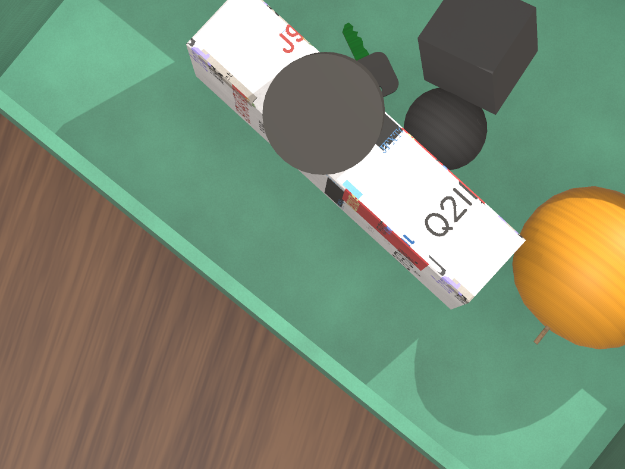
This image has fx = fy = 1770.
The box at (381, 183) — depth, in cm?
83.7 cm
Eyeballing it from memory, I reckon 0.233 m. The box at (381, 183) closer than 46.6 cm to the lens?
no
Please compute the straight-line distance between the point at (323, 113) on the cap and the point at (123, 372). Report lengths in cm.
20 cm
